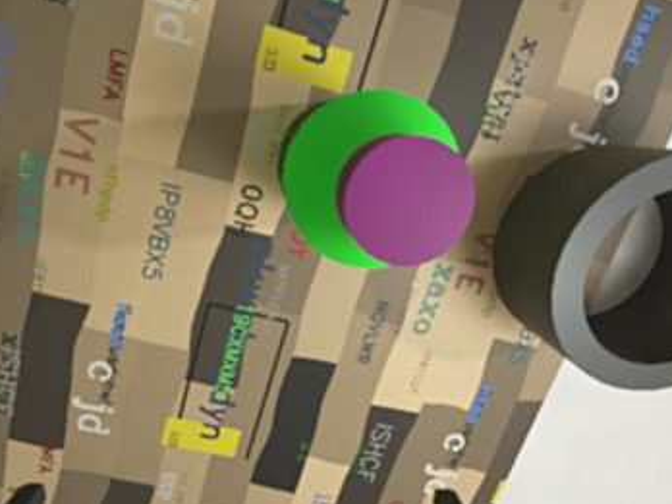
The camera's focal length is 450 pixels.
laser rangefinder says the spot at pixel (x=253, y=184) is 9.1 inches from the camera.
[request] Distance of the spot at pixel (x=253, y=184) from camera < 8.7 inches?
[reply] no
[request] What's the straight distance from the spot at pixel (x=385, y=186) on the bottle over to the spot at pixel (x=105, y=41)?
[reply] 6.7 inches
